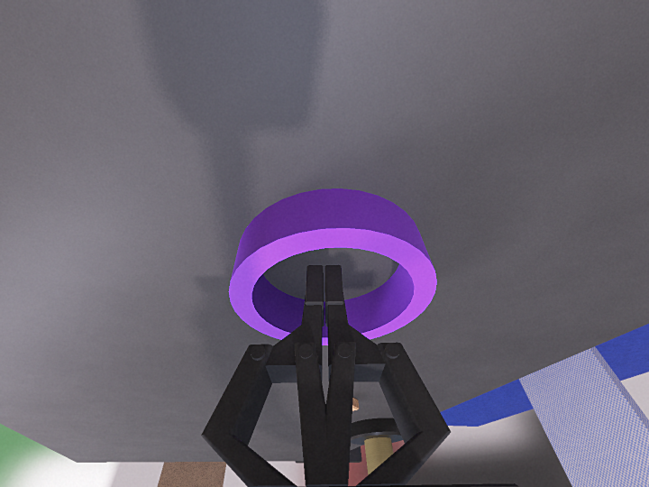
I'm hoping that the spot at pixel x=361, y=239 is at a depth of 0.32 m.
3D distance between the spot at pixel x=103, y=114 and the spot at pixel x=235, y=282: 0.073 m
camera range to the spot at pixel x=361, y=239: 0.103 m
